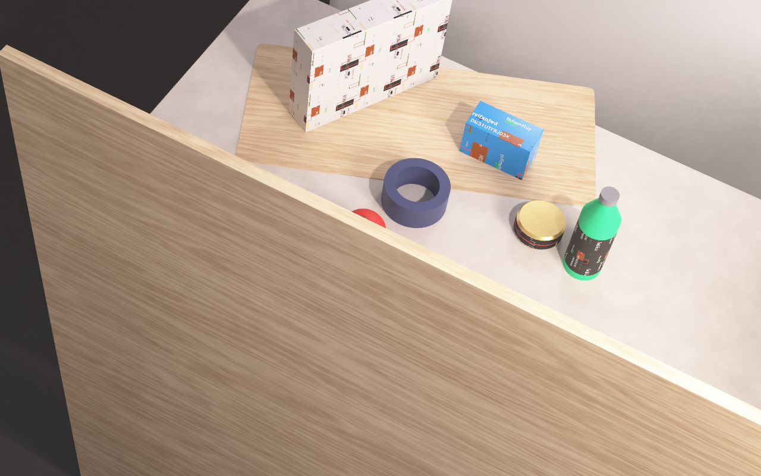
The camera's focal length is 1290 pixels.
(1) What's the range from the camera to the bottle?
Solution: 2.06 metres
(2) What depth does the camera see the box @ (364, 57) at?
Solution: 2.21 metres
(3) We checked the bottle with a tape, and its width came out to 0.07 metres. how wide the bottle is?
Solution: 0.07 metres
